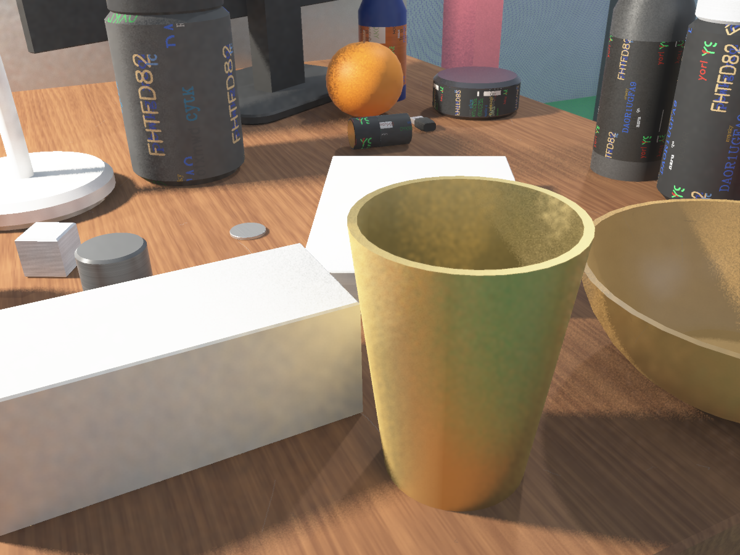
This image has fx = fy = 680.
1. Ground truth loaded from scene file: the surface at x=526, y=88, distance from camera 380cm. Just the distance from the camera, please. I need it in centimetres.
380cm.
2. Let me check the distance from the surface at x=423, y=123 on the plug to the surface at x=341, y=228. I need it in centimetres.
24.5cm.
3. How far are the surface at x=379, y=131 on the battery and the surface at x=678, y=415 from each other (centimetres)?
32.4cm.
